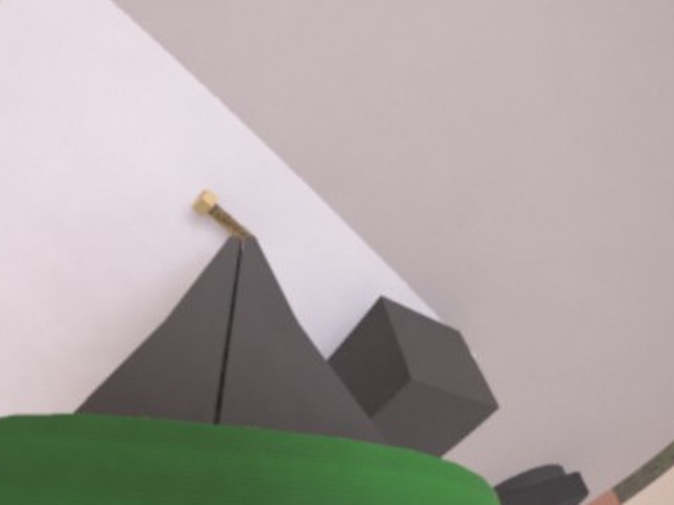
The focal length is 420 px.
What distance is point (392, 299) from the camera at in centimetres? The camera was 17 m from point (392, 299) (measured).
Roughly 16.7 centimeters. The 17 m figure must have the wrong number or unit.
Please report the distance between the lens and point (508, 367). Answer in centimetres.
20.2 centimeters
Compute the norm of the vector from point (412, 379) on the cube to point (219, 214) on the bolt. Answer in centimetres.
8.1 centimeters
